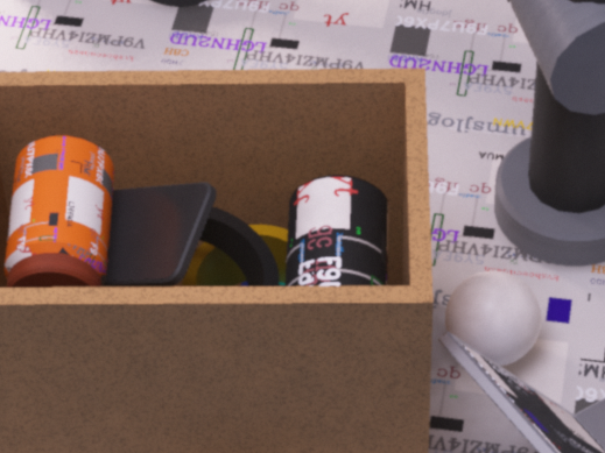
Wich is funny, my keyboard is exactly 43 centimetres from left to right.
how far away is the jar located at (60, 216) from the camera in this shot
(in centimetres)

136

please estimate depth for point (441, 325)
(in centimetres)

156

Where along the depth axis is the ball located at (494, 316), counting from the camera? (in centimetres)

149

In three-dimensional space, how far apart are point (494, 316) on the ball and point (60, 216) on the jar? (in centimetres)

32

